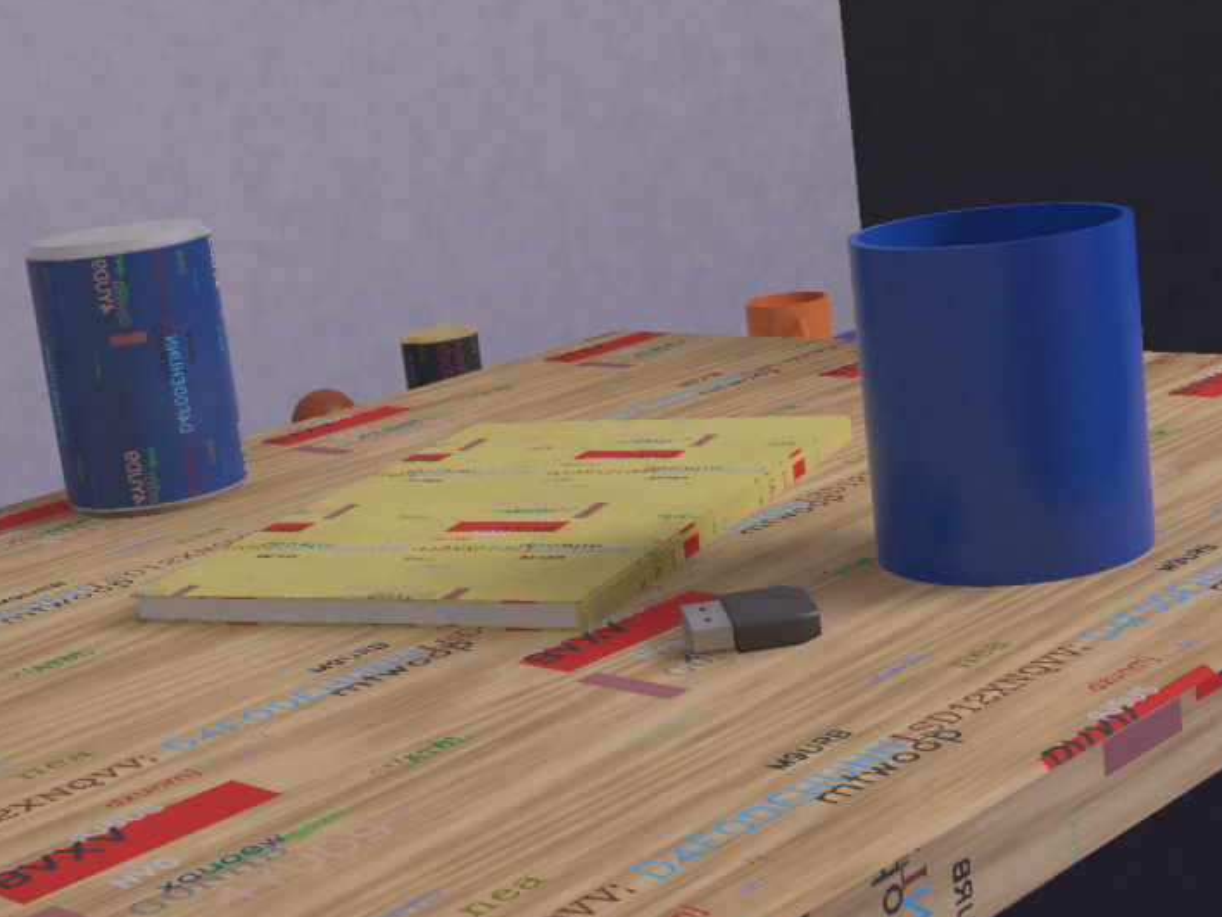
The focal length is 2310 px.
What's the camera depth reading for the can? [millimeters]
902 mm
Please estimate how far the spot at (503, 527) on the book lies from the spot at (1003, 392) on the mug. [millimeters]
196 mm
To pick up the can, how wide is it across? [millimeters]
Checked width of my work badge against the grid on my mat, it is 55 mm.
72 mm
